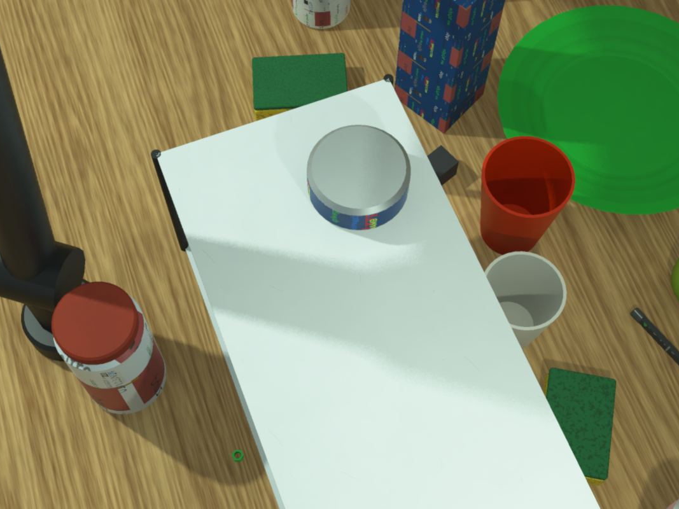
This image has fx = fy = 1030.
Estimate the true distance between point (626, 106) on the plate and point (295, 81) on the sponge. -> 361 millimetres.
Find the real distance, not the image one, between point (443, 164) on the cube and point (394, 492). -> 410 millimetres.
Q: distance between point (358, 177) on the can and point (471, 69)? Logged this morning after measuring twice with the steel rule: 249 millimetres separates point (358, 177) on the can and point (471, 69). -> 249 millimetres.
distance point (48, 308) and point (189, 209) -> 140 millimetres.
